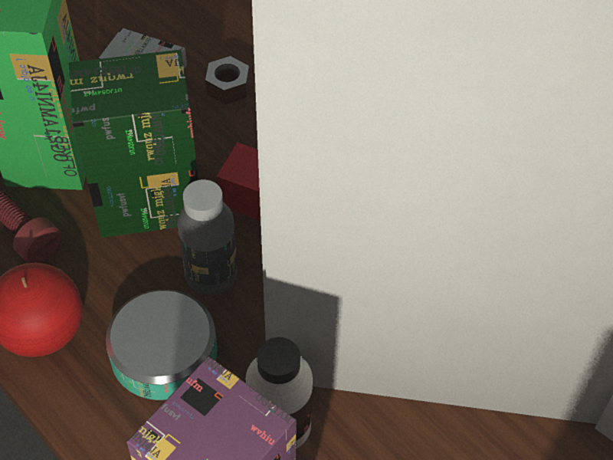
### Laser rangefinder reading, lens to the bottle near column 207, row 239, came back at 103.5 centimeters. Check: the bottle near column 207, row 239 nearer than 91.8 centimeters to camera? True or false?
False

